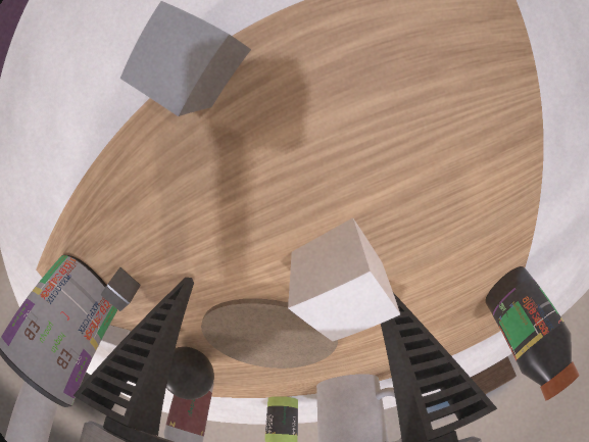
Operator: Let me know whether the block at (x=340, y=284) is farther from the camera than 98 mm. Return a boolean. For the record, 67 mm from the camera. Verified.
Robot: false
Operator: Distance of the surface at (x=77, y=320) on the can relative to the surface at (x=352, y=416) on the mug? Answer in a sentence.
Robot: Measured in 3D, the distance from the surface at (x=352, y=416) on the mug to the surface at (x=77, y=320) on the can is 220 mm.
